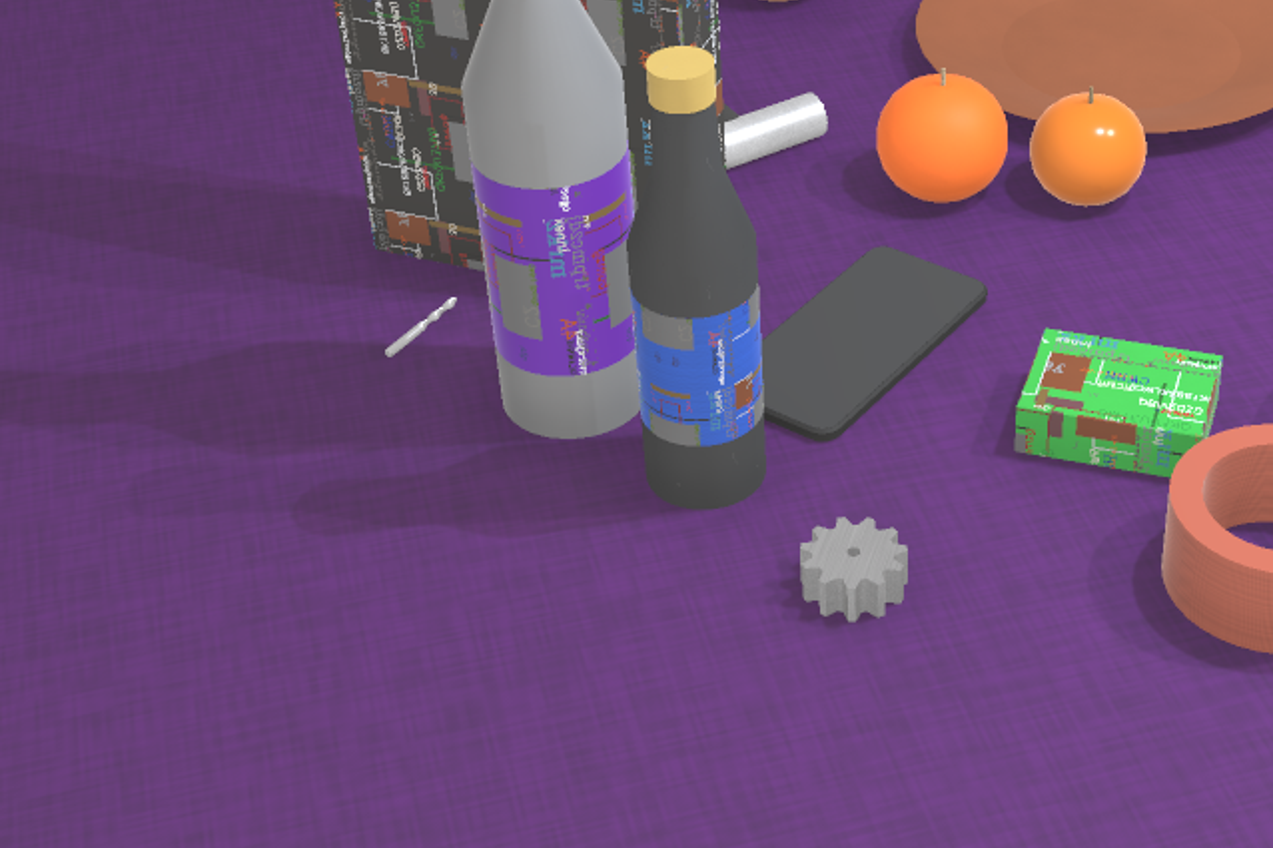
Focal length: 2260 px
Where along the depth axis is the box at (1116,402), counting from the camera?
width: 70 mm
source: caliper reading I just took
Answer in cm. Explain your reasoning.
Real size = 7.0 cm (your figure)
Edge pixels: (1023, 388), (1212, 419)
Size in pixels = √((1212 - 1023)² + (419 - 388)²) = 192 px
Depth = focal length · real size / size in pixels = 2260 · 7.0 / 192 = 82.4 cm
